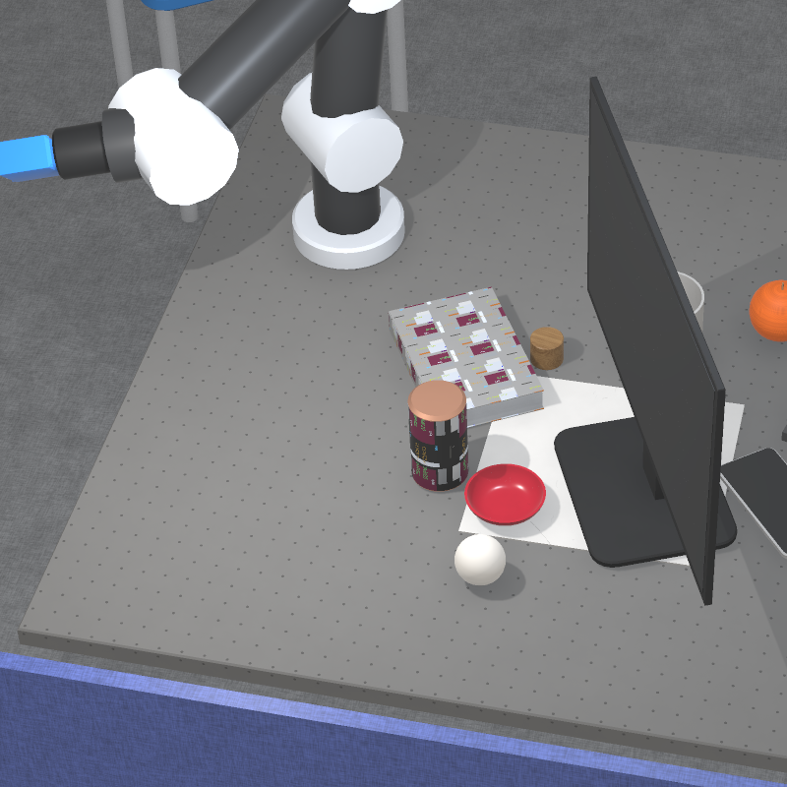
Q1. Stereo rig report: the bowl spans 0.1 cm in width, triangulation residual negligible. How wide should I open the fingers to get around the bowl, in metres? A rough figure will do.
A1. It looks closer to 0.1 m, so I'd double-check that 0.1 cm.

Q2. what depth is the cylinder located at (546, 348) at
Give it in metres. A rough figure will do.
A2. roughly 3.2 m

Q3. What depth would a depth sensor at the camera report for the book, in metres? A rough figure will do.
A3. roughly 3.2 m

